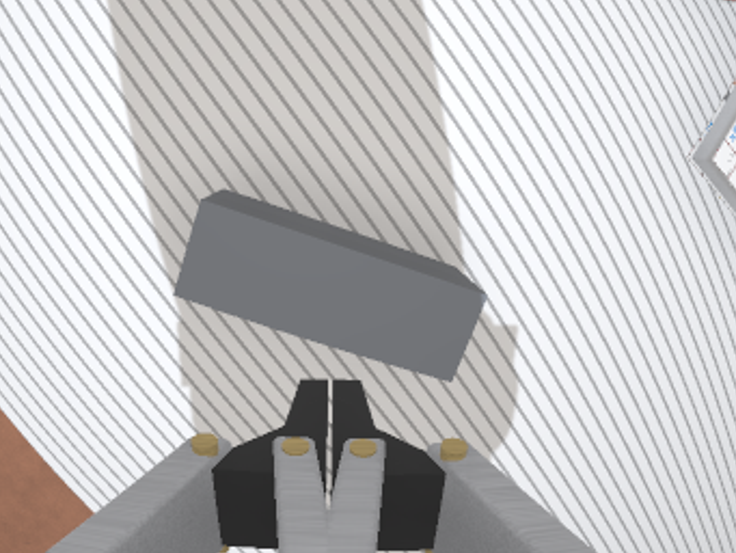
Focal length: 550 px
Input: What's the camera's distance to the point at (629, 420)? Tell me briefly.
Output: 28.4 centimeters from the camera.
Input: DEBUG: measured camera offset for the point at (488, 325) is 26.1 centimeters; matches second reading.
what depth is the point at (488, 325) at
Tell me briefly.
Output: The answer is 26.1 centimeters.
